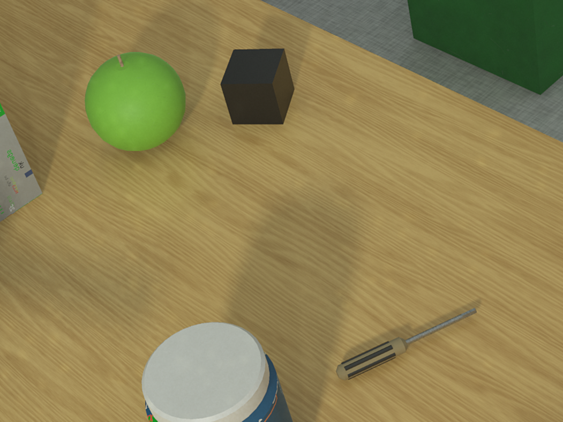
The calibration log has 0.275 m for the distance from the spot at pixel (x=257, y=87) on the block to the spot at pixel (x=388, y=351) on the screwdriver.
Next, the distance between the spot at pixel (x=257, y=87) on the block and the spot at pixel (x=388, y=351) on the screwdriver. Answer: 0.275 m.
